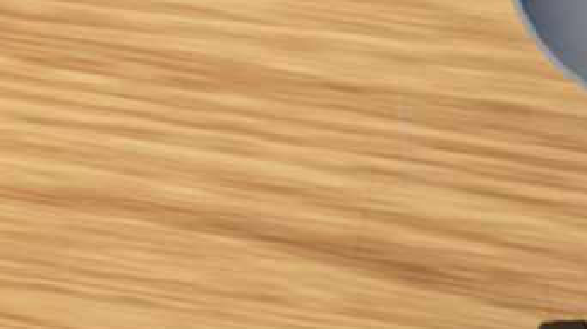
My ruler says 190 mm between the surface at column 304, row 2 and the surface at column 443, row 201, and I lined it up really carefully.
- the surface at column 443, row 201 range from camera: 693 mm.
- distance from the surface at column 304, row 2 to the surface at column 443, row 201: 190 mm.
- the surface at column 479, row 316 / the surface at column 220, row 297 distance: 212 mm.
